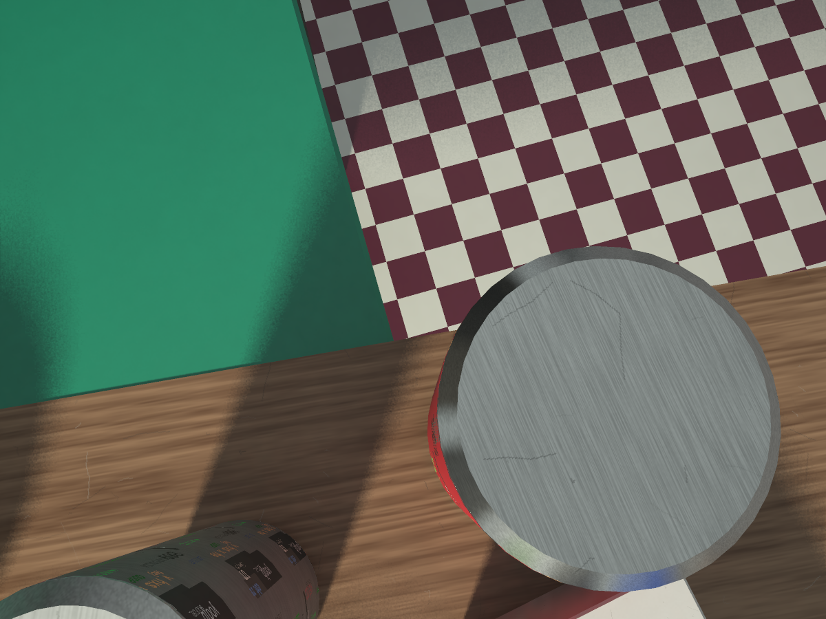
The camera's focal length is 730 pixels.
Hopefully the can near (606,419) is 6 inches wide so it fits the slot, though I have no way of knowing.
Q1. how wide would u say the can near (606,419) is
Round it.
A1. 3 inches wide.

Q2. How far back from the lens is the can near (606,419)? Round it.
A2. 6 inches.

